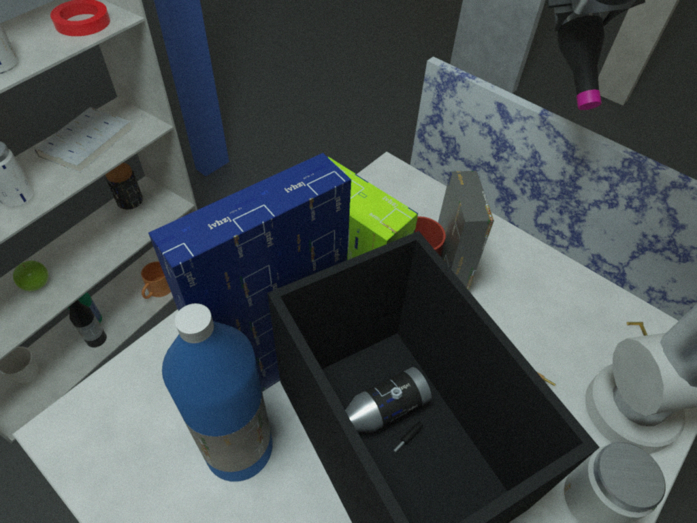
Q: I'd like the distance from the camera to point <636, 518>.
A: Roughly 58.4 centimeters.
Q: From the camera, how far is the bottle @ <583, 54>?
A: Roughly 73.3 centimeters.
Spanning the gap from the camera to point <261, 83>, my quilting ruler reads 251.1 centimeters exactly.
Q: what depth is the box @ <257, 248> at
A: Roughly 52.6 centimeters.
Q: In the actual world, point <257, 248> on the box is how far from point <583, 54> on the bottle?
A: Roughly 53.6 centimeters.
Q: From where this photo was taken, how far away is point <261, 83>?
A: 251.1 centimeters.
